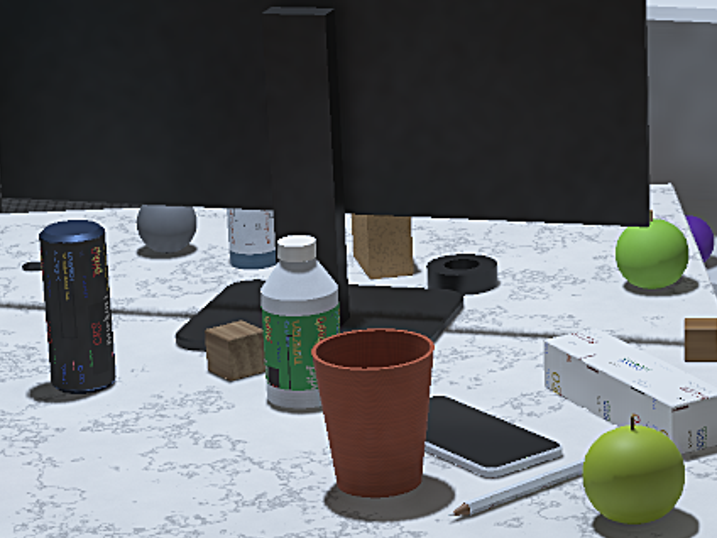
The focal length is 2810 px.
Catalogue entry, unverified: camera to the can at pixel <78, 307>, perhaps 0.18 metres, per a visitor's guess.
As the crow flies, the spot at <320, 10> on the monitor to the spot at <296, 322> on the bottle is 0.28 metres.
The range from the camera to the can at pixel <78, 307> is 2.26 metres.
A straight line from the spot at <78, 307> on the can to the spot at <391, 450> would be 0.35 metres long.
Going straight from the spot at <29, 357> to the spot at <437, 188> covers 0.37 metres.
